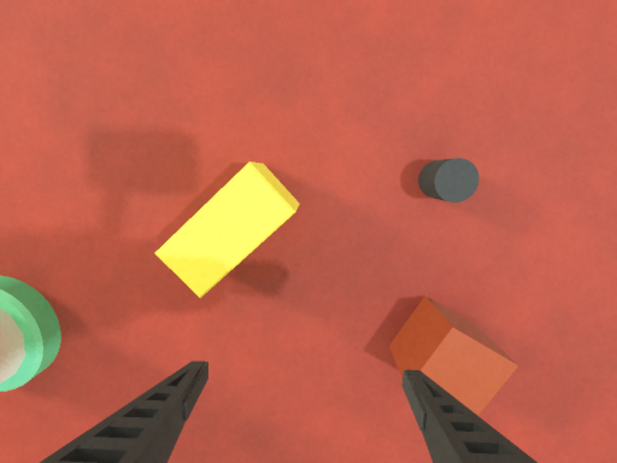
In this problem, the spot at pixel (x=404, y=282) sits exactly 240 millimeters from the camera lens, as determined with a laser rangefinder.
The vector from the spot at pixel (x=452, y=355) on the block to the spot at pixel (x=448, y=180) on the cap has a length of 109 millimeters.
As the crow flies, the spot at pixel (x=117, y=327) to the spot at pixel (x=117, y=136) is 148 millimeters.
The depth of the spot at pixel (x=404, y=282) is 240 millimeters.
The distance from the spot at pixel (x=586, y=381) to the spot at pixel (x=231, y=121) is 341 millimeters.
